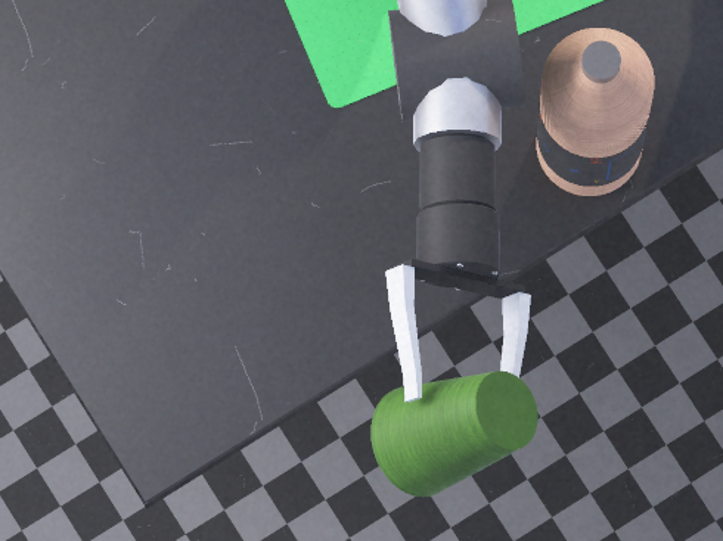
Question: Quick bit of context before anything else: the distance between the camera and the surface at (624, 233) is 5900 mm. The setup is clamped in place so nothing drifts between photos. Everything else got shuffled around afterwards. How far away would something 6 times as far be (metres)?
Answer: 35.4 meters

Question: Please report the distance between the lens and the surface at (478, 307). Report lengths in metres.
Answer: Around 5.89 meters

